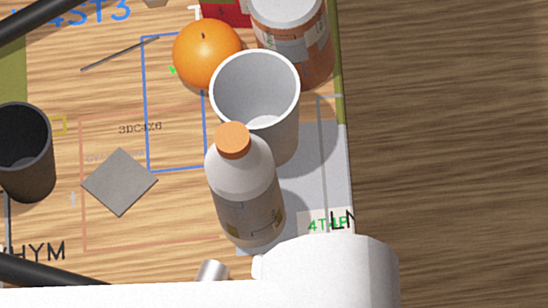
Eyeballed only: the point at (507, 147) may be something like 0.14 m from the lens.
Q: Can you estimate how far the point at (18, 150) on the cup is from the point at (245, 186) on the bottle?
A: Straight line: 0.25 m.
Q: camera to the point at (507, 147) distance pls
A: 3.73 m or so.
